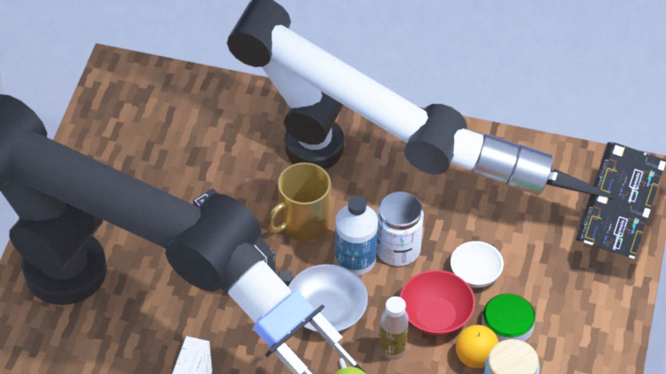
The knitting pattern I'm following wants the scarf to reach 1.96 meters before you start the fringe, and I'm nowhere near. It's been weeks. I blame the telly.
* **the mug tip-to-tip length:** 0.13 meters
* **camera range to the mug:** 2.99 meters
